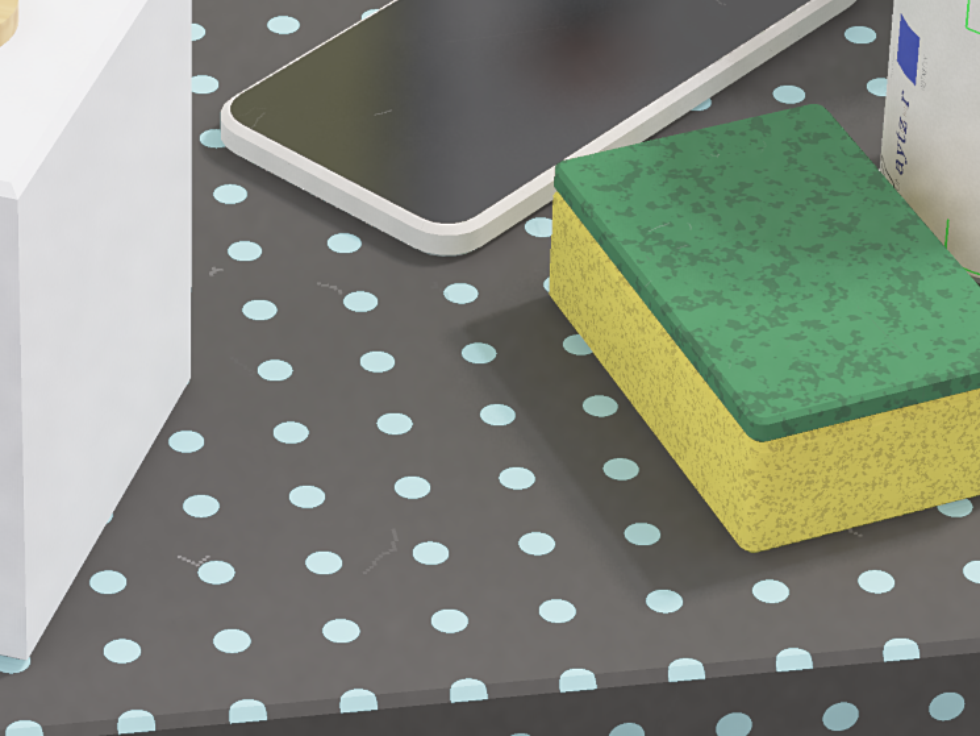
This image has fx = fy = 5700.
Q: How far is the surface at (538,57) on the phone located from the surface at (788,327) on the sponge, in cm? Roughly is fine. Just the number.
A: 14
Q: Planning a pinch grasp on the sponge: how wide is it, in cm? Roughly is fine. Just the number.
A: 7
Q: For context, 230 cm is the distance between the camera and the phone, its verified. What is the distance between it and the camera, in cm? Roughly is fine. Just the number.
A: 230
